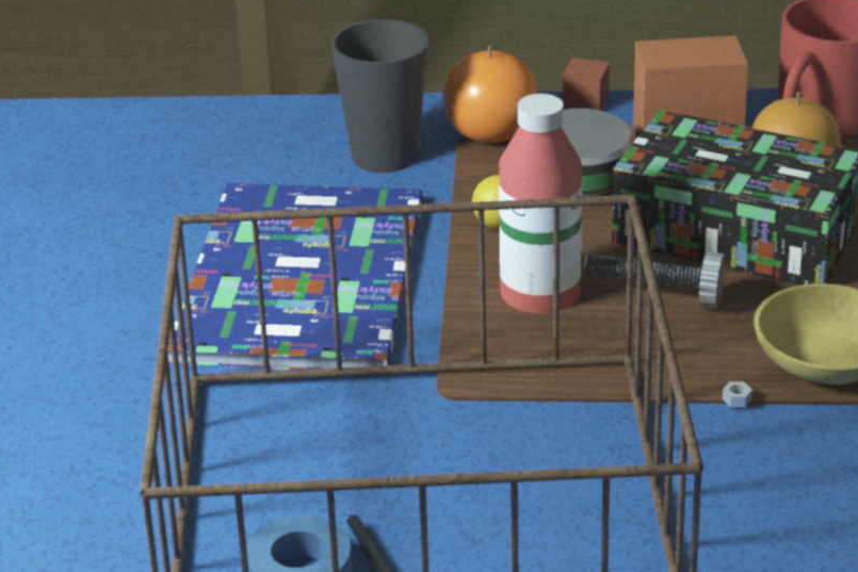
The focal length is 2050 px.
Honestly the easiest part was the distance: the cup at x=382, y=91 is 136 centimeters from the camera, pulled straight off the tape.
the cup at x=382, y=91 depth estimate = 136 centimeters
